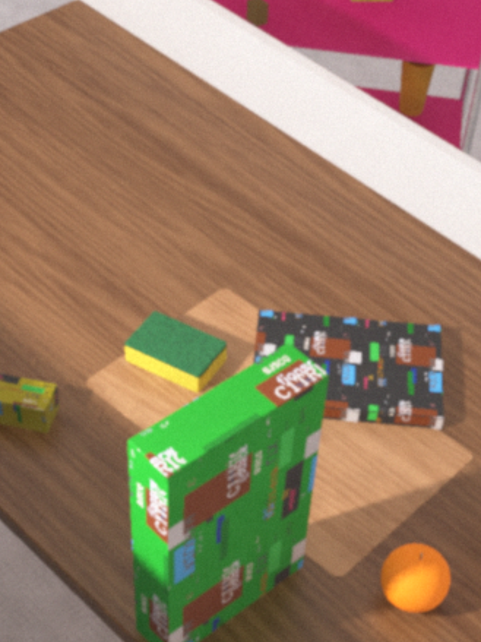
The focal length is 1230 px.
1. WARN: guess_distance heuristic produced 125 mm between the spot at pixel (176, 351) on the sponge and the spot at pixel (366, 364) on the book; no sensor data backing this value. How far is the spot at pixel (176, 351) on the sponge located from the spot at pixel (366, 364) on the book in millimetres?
240
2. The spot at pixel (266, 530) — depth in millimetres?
1232
